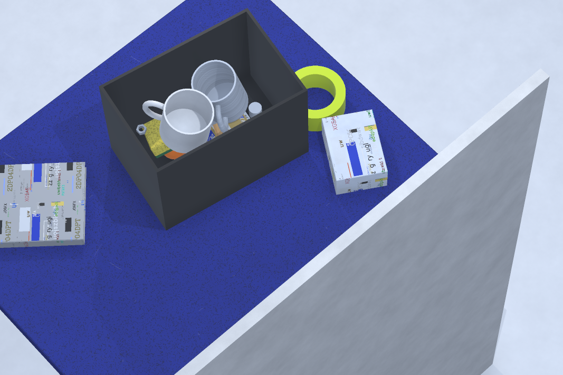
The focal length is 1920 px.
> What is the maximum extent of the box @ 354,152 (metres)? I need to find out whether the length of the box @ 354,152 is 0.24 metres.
0.14
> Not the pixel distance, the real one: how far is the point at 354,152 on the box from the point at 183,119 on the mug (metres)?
0.32
